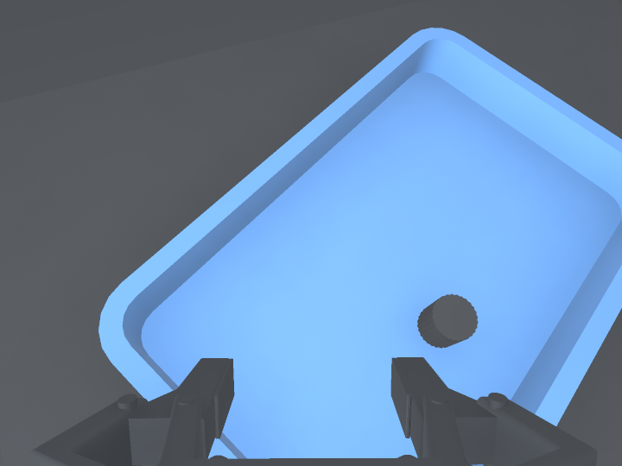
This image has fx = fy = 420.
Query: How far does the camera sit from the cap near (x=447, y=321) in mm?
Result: 156 mm.
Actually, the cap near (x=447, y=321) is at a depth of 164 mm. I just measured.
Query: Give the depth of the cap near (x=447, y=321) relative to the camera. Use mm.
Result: 164 mm.
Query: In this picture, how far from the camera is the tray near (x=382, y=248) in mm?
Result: 194 mm.
